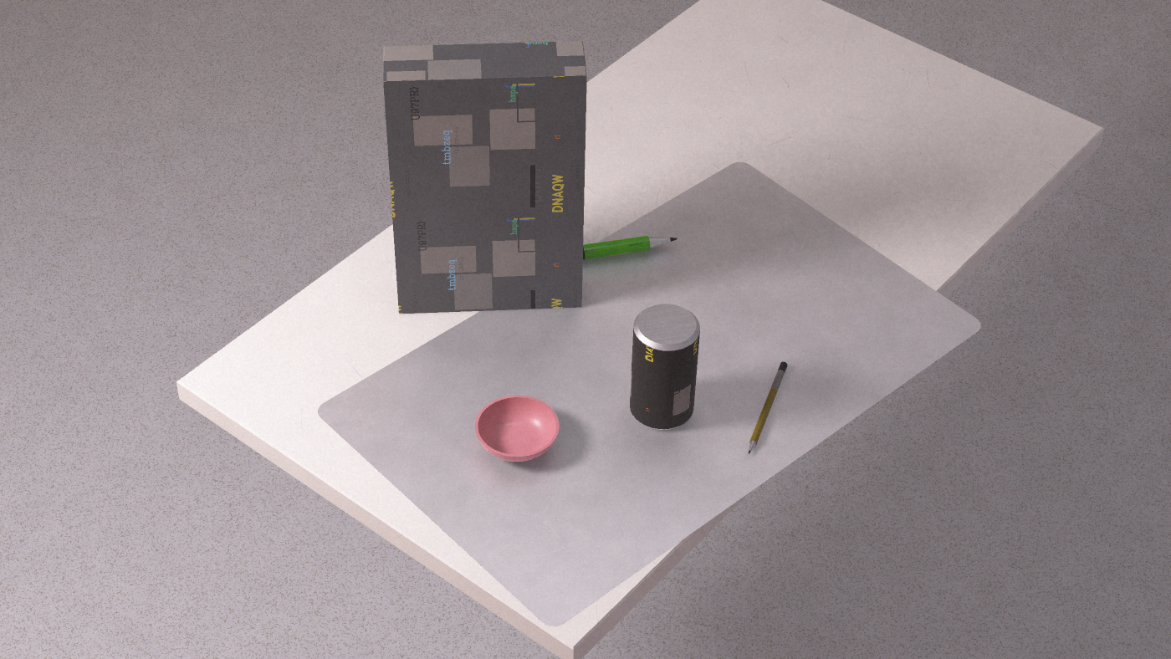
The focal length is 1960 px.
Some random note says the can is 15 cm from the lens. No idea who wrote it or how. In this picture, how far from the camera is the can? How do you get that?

Physical size ≈ 6.5 cm
Edge pixels: (631, 365), (696, 368)
Apparent size = √((696 - 631)² + (368 - 365)²) = 65 px
Distance from the camera = focal length × physical size / apparent size = 1960 × 6.5 / 65 = 196.0 cm
